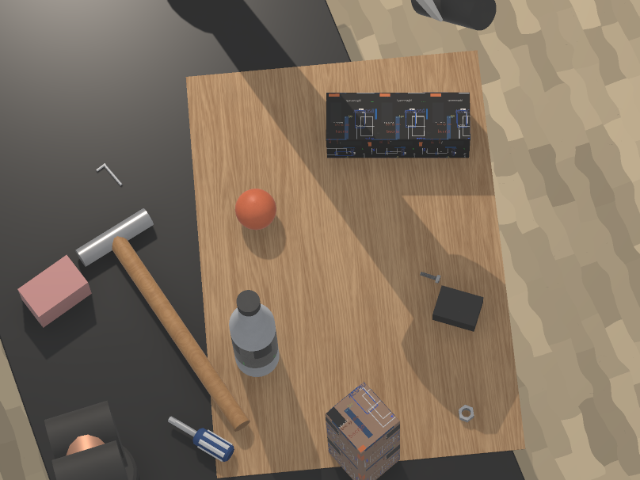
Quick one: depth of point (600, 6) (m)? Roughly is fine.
4.4
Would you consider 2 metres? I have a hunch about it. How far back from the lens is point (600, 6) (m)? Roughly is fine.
4.4
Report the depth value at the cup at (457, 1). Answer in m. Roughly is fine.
3.4
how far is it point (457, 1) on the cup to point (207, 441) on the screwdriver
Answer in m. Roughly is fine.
0.7
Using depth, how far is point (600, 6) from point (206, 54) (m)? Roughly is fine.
1
